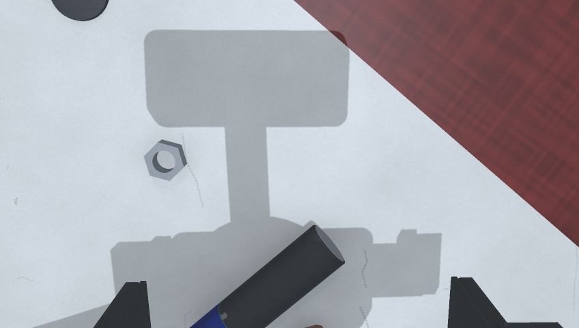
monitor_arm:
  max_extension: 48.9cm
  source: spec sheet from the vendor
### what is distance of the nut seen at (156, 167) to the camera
17cm

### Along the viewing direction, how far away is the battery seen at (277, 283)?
16.7cm

